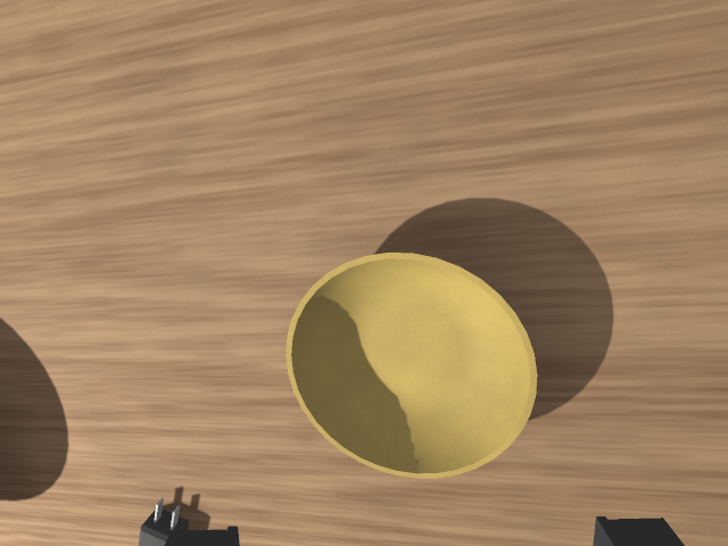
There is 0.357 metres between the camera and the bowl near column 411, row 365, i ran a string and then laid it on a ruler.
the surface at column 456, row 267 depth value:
0.291 metres
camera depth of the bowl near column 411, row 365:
0.357 metres
